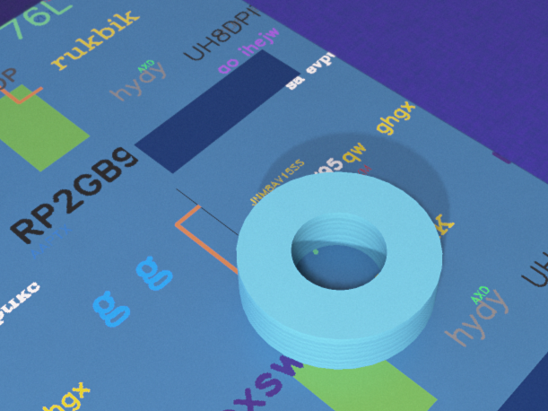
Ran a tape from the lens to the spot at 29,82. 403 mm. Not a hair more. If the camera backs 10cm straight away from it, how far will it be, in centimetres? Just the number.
50.3
